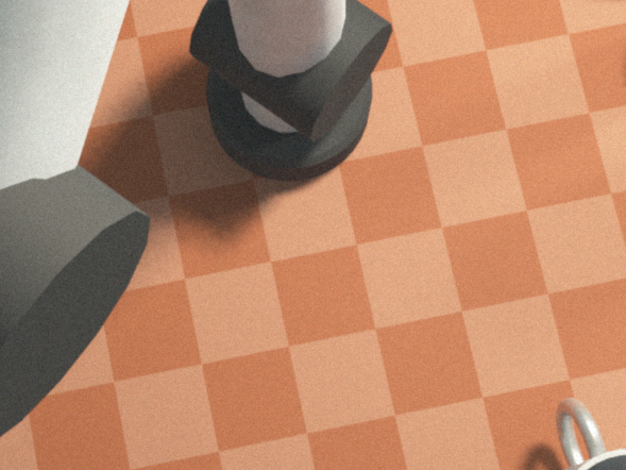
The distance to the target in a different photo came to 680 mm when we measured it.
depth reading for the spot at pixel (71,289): 341 mm.
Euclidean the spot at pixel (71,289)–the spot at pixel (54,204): 23 mm.
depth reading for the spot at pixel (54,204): 332 mm.
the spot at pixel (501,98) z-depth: 879 mm.
